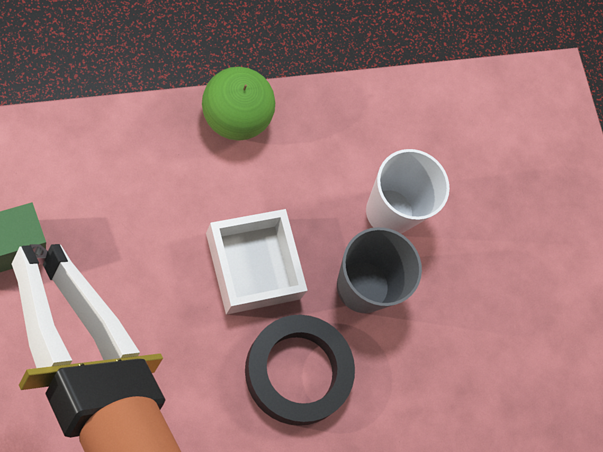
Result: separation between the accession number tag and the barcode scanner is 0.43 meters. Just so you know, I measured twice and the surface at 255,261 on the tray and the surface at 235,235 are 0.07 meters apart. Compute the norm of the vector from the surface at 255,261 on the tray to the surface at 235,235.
0.07 meters
